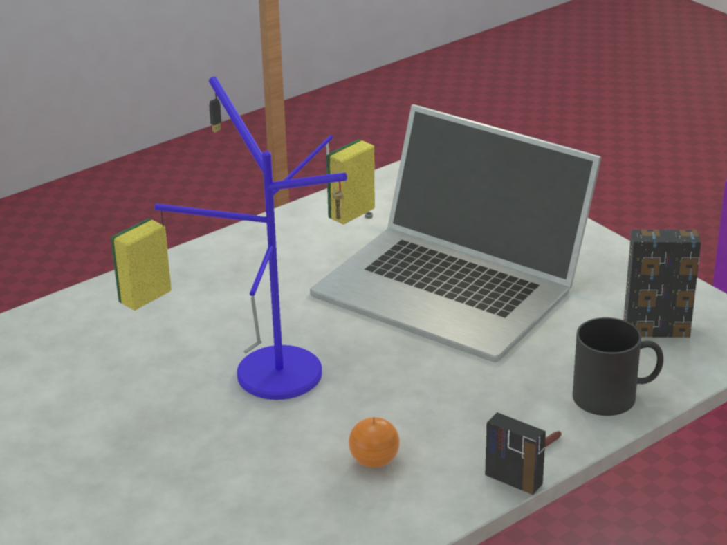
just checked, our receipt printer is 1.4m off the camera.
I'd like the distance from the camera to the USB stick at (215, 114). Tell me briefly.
The depth of the USB stick at (215, 114) is 2.19m.
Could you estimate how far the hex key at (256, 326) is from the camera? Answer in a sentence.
The camera sees the hex key at (256, 326) at a depth of 2.06m.
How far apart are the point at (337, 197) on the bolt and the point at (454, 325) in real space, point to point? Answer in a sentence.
From the point at (337, 197) on the bolt to the point at (454, 325) it is 0.4m.
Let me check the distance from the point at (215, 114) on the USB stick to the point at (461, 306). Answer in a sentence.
The segment joining the point at (215, 114) on the USB stick and the point at (461, 306) has a length of 0.5m.
